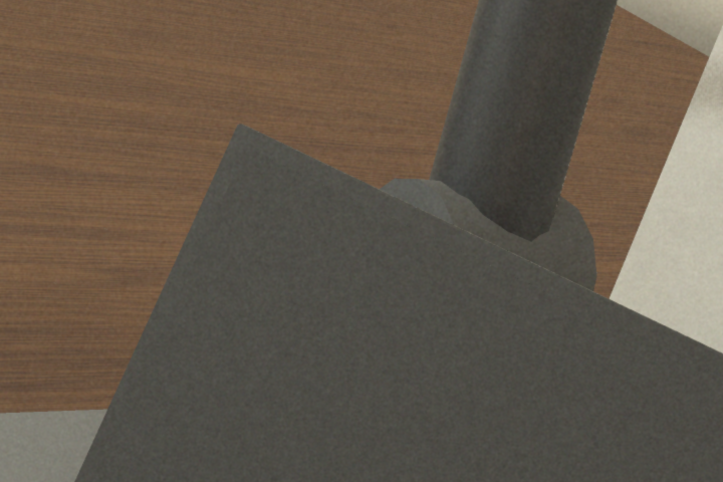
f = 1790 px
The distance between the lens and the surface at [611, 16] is 0.84 metres.
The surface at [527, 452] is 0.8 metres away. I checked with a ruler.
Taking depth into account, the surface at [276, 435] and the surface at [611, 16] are 0.25 metres apart.
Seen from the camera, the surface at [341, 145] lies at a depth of 3.83 metres.
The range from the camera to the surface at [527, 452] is 0.8 metres.
